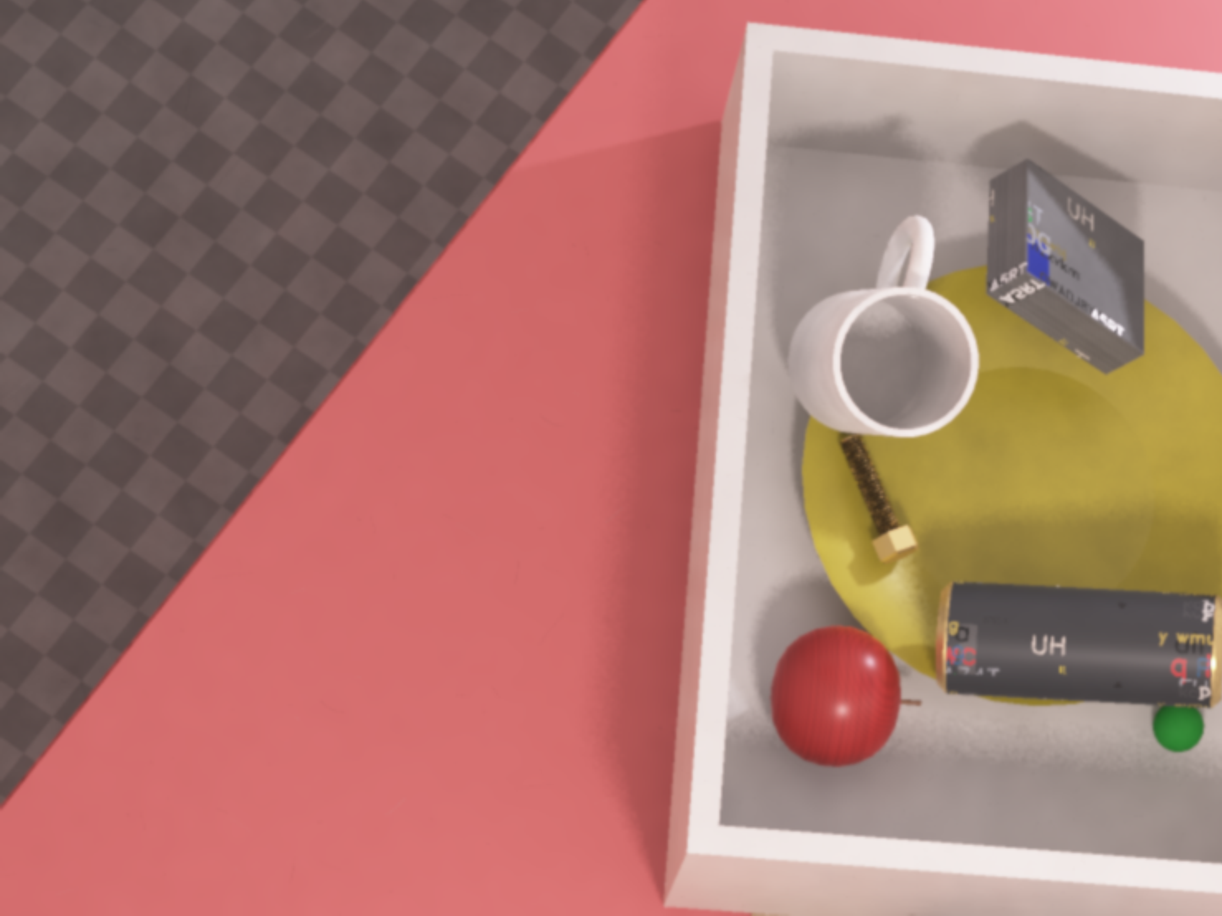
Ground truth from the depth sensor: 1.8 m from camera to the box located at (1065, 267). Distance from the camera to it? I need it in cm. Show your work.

Depth = 180.0 cm (your figure)
There's nothing to calculate: the depth is 180.0 cm.
